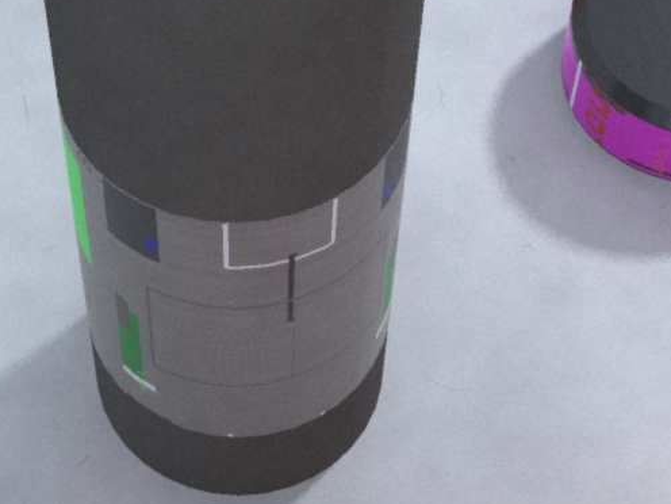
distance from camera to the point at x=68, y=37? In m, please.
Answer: 0.484 m
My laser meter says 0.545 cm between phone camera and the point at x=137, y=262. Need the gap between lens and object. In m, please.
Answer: It looks closer to 0.545 m, so I'd double-check that 0.545 cm.
